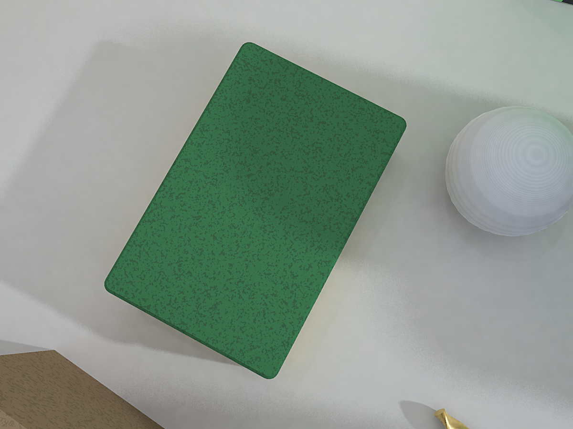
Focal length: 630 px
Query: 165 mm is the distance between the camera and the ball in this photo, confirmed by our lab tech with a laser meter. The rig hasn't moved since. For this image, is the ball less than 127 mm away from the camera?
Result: nope
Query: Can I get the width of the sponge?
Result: 53 mm
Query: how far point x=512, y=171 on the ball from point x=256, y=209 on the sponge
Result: It comes to 69 mm.
